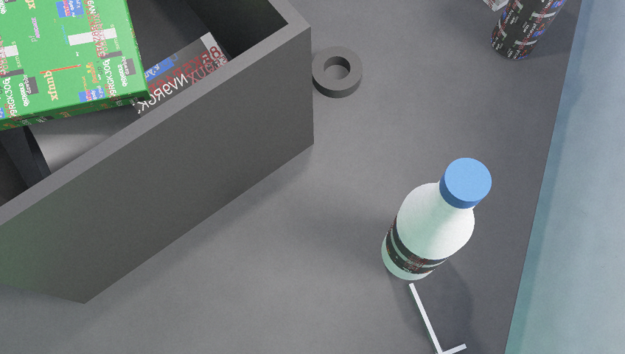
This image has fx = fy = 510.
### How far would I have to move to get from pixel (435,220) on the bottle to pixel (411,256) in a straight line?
2.9 inches

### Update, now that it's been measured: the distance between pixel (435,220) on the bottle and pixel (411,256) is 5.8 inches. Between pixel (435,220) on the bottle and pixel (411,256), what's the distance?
5.8 inches

